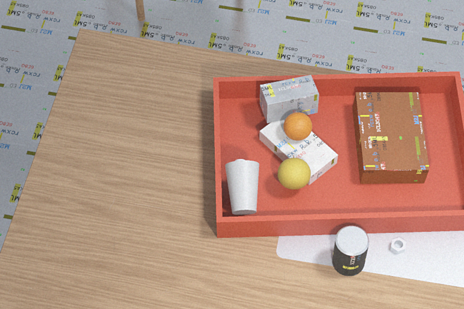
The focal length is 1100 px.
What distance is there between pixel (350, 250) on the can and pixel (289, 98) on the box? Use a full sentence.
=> Pixel (350, 250) on the can and pixel (289, 98) on the box are 0.42 meters apart.
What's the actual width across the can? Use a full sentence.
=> Width-wise, the can comes in at 0.07 meters.
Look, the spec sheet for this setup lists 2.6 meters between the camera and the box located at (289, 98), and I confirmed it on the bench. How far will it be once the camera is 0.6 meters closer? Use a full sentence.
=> That would be 2 meters.
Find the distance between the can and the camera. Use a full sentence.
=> The depth of the can is 2.39 meters.
